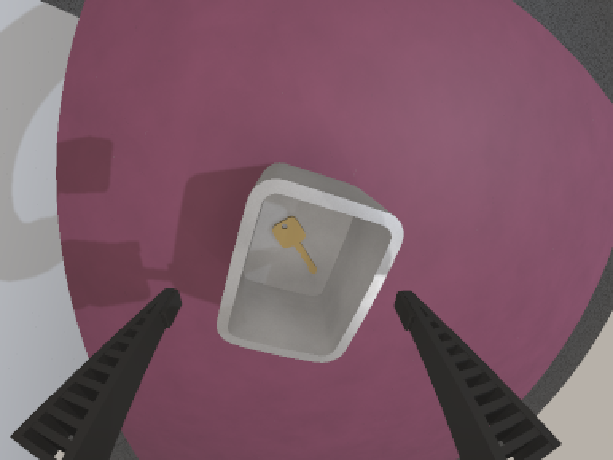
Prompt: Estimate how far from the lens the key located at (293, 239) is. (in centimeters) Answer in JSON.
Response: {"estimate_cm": 18.5}

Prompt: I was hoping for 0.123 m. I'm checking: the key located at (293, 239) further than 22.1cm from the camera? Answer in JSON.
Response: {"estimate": false}

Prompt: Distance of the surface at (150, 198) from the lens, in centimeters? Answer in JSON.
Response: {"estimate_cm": 17.4}

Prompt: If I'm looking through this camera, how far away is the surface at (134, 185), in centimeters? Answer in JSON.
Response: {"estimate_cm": 16.9}

